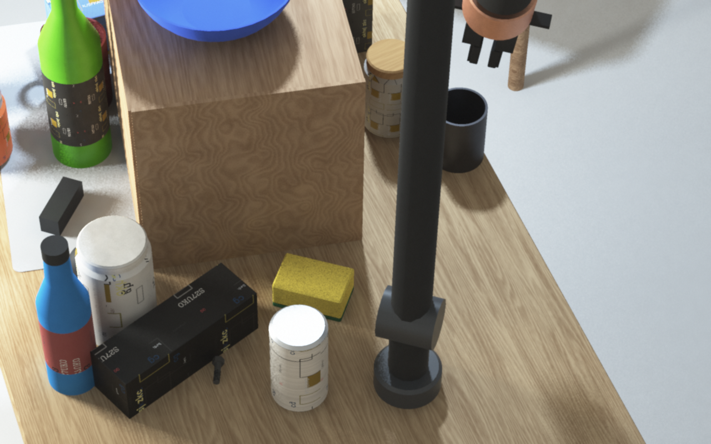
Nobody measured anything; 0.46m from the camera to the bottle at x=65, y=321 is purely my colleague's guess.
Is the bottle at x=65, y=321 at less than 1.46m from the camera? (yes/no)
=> No
